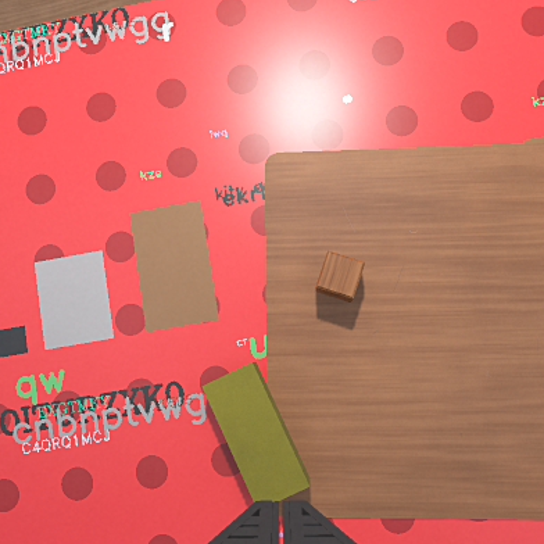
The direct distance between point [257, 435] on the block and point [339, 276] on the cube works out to 108 mm.
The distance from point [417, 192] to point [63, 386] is 268 mm.
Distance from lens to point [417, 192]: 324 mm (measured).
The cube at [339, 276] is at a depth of 295 mm.
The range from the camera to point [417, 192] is 324 mm.
